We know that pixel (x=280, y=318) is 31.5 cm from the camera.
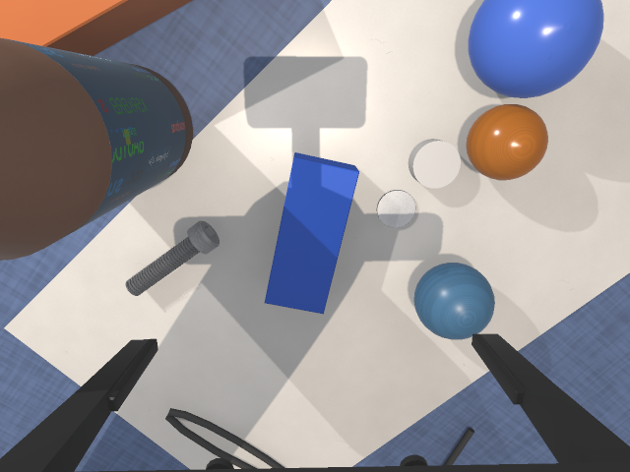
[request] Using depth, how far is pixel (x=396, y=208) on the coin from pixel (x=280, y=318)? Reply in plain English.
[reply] I get 11.9 cm.
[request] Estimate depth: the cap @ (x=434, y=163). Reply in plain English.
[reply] The camera is 26.7 cm from the cap @ (x=434, y=163).
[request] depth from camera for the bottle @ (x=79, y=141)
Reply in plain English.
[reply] Depth: 13.6 cm.
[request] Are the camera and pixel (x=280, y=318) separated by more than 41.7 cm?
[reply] no
